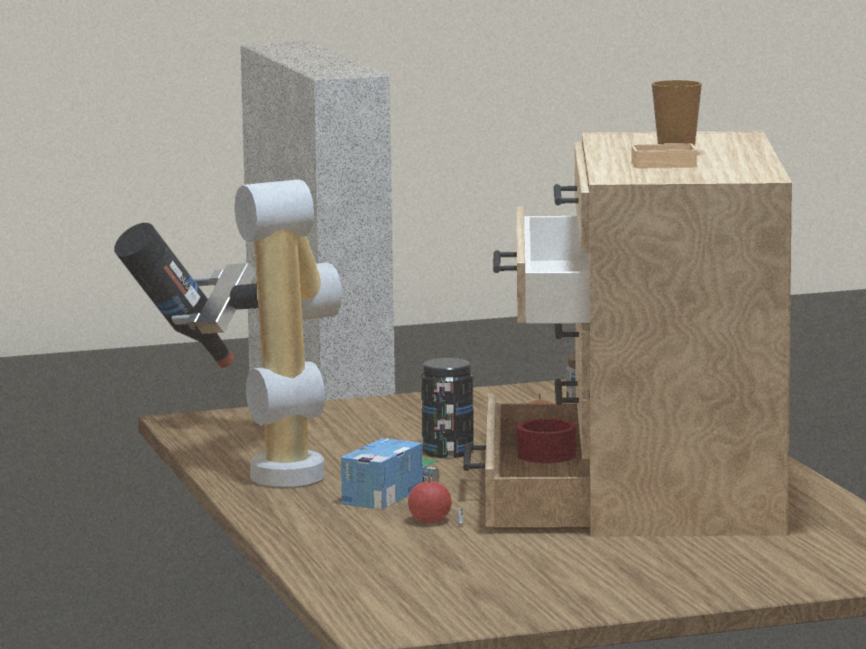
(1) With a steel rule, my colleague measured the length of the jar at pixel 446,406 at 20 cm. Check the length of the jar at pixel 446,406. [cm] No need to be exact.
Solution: 20 cm
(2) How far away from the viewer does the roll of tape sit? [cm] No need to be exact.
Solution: 578 cm
